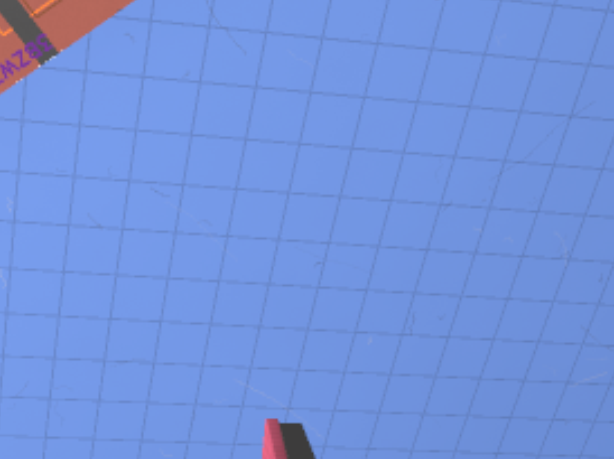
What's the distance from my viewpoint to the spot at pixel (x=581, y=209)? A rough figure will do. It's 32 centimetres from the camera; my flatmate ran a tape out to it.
32 centimetres

